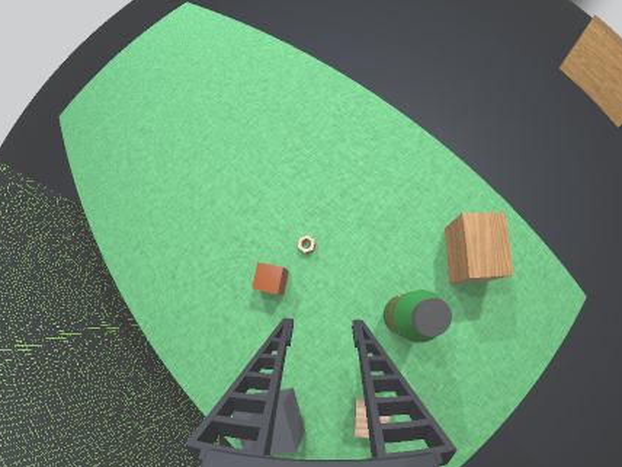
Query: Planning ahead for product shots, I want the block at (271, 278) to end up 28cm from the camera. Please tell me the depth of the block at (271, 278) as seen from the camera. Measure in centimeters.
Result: 31.4cm.
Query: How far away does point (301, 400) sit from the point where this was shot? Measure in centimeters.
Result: 30.1cm.
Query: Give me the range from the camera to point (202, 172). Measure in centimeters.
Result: 40.2cm.
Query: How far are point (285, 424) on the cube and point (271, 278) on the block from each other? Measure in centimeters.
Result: 16.1cm.
